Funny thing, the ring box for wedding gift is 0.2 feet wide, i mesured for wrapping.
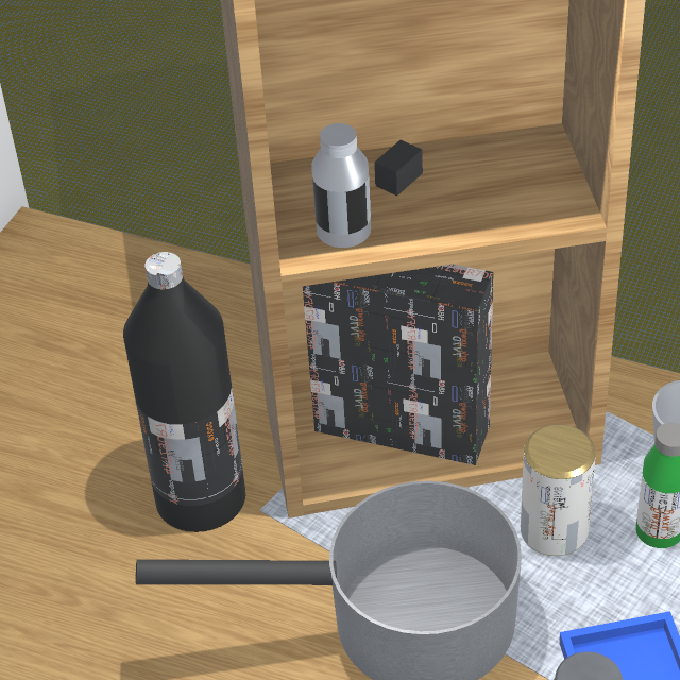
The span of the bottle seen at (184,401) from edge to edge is 0.3 feet.
